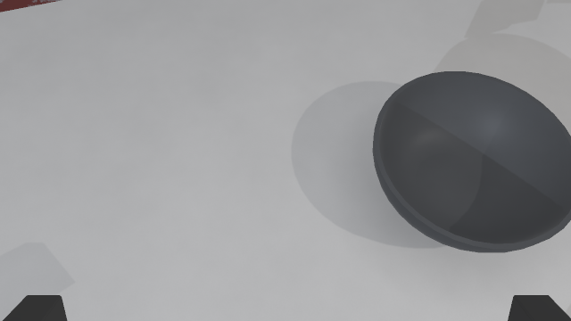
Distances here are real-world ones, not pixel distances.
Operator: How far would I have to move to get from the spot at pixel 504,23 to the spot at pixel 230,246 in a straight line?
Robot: Approximately 12 inches
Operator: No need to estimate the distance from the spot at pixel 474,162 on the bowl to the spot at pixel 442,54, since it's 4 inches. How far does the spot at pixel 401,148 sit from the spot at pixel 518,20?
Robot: Approximately 7 inches
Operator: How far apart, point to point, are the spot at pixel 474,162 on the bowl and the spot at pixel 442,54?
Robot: 4 inches
